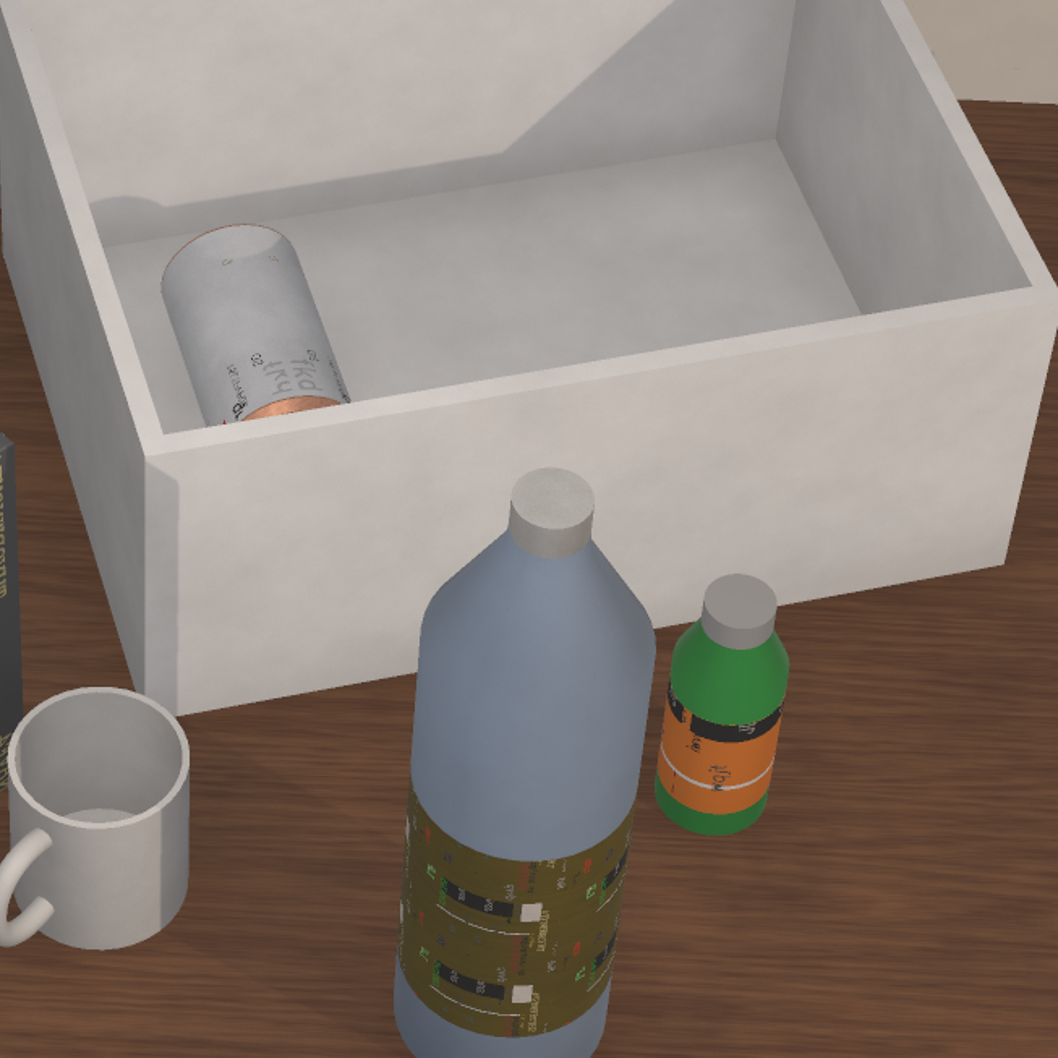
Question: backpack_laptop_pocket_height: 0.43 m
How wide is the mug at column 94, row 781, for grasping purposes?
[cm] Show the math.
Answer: Depth ≈ 172.8 cm
Endpoints: (10, 814), (188, 821)
Size in pixels = √((188 - 10)² + (821 - 814)²) = 178 px
Focal length ≈ 4230 px
Actual size = depth · size in pixels / focal length = 172.8 · 178 / 4230 = 7.3 cm
